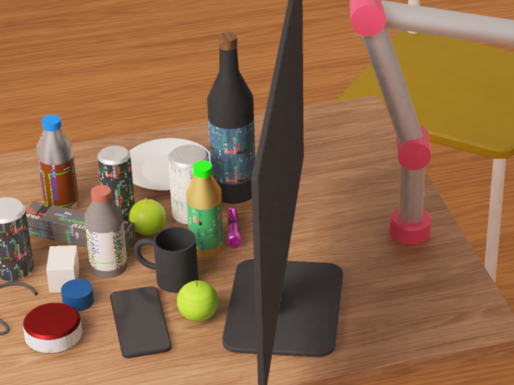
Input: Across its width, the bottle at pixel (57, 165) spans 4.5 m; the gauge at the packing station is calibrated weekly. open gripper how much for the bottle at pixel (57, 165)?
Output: I think there's been a mix-up: it looks like 0.06 m, not 4.5 m.
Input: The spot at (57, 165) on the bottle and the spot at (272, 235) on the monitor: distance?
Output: 0.57 m
